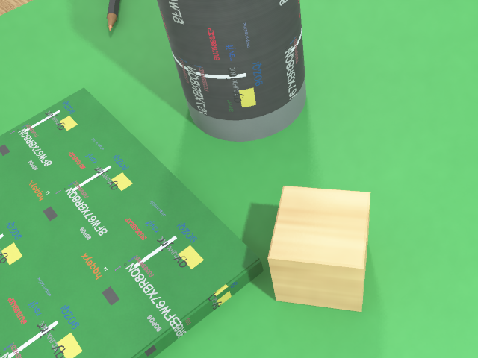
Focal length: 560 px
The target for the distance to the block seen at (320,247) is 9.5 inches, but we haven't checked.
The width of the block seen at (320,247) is 1.3 inches.
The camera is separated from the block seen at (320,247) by 7.6 inches.
